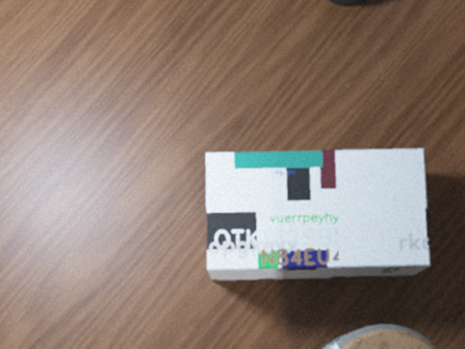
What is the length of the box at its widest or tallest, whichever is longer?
12.2cm
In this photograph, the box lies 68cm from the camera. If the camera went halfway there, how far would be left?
34cm
